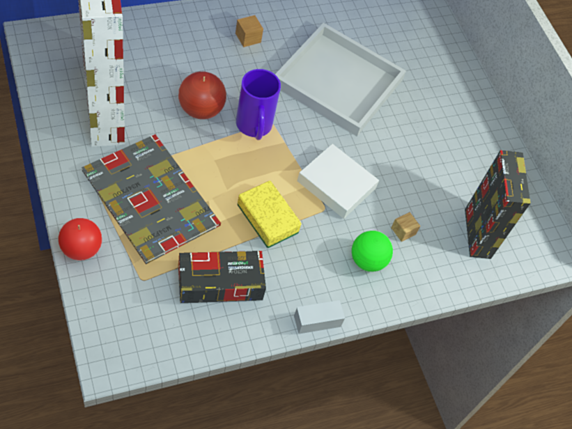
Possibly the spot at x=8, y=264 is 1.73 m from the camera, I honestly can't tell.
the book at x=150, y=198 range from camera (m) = 1.42
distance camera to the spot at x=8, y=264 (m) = 2.26
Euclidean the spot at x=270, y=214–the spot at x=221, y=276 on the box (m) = 0.15
